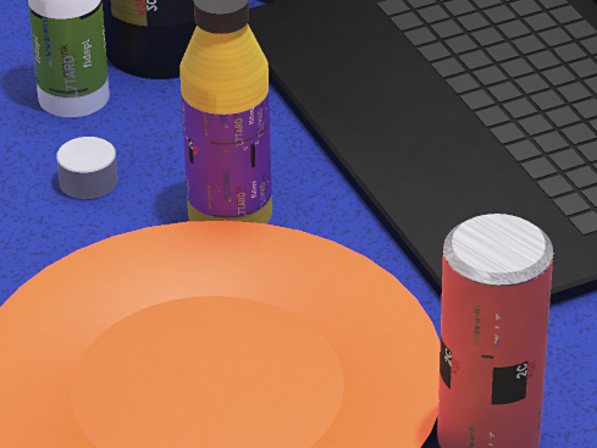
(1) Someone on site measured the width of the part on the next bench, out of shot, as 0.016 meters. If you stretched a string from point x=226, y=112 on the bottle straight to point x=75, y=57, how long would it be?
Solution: 0.161 meters
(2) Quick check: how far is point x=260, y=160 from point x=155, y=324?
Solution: 0.114 meters
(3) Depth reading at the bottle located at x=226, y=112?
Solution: 1.286 meters
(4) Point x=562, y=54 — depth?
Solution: 1.459 meters
